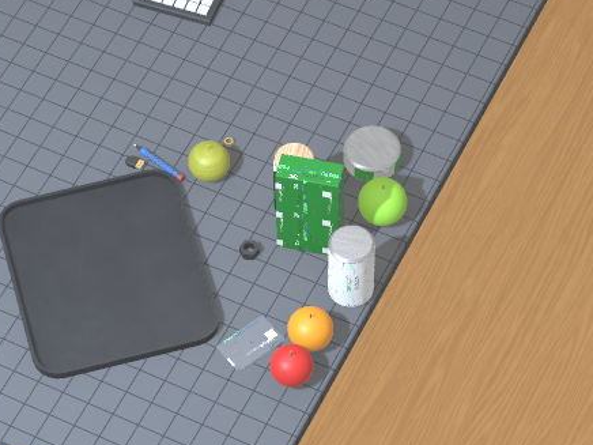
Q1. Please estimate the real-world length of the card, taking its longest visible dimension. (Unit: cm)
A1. It measures roughly 8 cm.

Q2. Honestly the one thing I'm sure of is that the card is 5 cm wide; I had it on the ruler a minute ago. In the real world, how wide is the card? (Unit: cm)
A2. According to the information above, 5 cm.

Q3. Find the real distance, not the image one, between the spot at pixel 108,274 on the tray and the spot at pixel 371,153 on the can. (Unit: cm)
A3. It comes to 42 cm.

